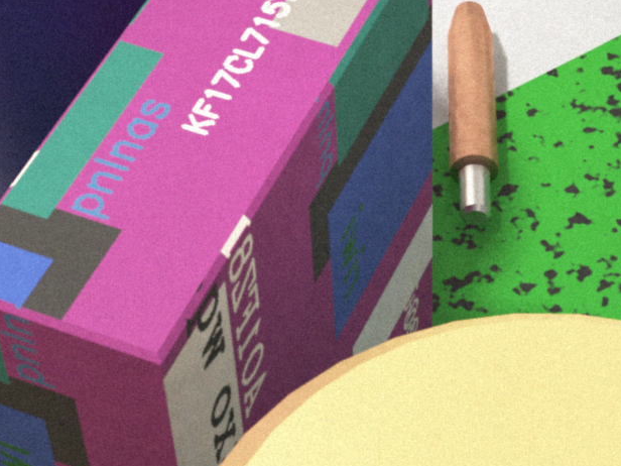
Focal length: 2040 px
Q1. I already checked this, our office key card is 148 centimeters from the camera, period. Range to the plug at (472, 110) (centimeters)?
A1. 36.6cm.

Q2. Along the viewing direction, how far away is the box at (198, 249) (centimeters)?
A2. 23.3cm.

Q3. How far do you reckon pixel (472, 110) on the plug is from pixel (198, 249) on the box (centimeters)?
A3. 14.1cm.

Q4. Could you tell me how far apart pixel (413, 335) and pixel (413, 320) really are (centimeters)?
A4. 11.2cm.

